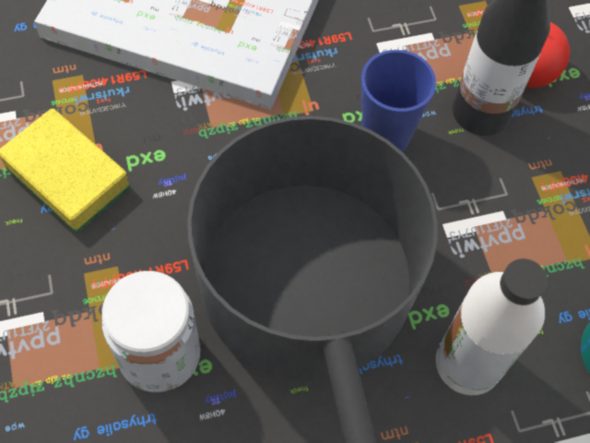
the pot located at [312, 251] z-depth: 824 millimeters.
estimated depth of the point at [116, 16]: 910 millimeters.
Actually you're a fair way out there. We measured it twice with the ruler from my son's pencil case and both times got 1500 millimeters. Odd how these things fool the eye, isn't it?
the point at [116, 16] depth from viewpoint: 1500 millimeters.
